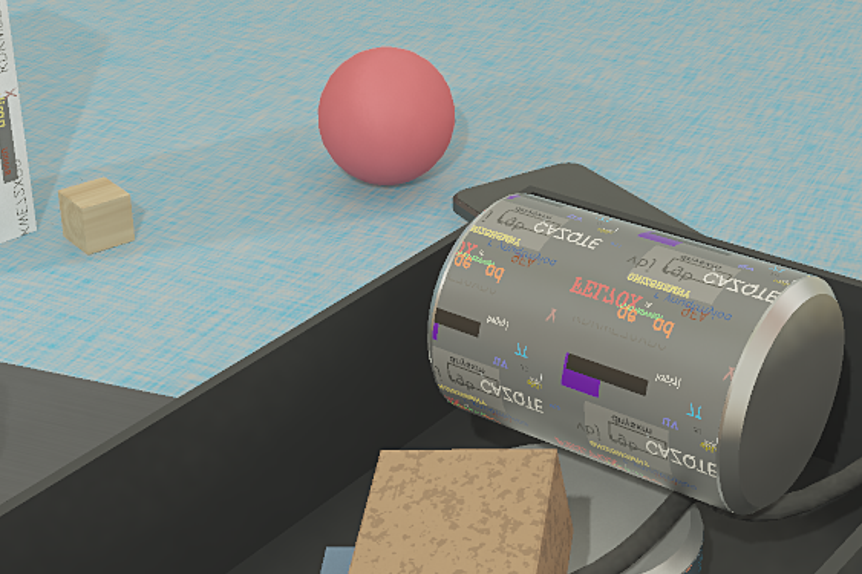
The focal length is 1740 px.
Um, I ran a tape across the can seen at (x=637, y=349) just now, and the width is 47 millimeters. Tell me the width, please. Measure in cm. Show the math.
Physical size = 4.7 cm, as given
No estimate is needed, so the answer is 4.7 cm.
